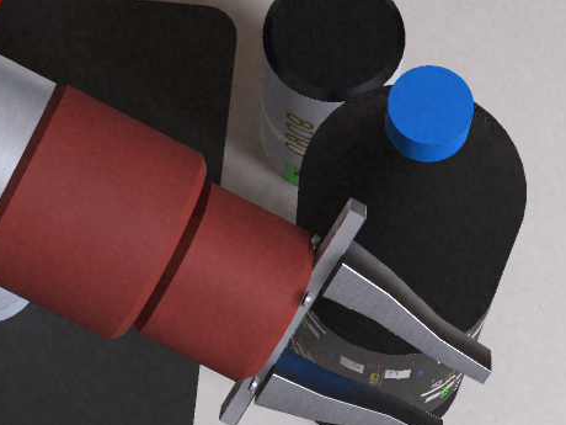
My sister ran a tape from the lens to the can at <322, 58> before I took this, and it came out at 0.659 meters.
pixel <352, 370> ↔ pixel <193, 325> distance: 0.204 meters
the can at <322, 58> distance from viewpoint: 0.659 meters
